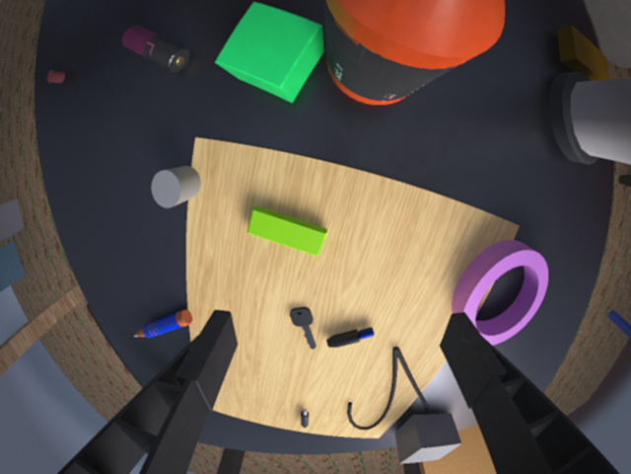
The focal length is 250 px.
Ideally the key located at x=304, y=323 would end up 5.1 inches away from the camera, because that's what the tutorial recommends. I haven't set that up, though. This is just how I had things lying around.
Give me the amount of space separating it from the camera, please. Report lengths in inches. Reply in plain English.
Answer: Roughly 8.2 inches from the viewpoint.
